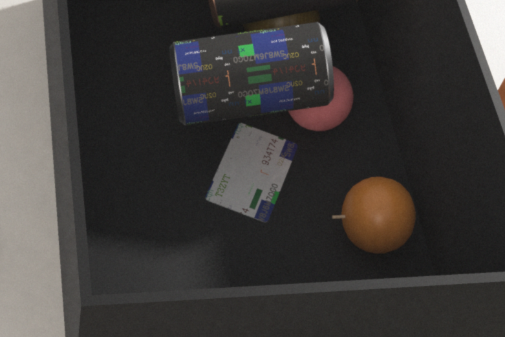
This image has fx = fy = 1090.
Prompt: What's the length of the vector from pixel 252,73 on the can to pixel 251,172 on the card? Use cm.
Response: 10.3

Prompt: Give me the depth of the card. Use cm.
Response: 89.5

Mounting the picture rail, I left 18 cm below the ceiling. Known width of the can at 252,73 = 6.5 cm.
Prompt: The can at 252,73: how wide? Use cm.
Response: 6.5

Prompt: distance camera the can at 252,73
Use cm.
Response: 82.8

